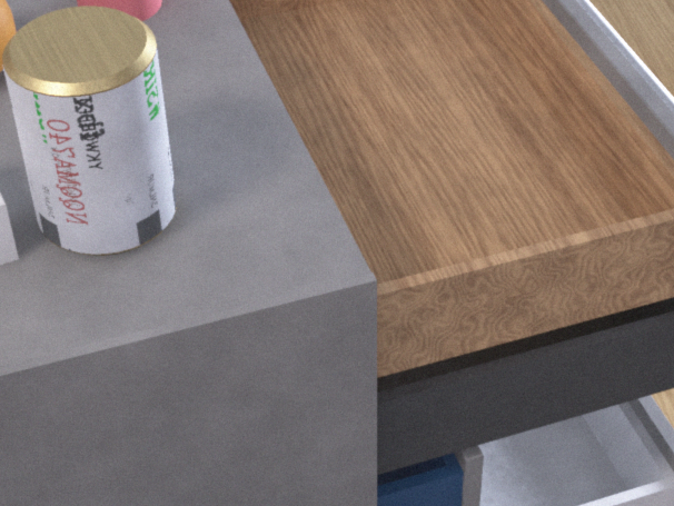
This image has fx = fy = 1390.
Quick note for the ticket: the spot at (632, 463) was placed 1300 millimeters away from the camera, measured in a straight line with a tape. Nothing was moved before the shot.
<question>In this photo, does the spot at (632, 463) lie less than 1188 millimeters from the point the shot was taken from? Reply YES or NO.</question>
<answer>NO</answer>
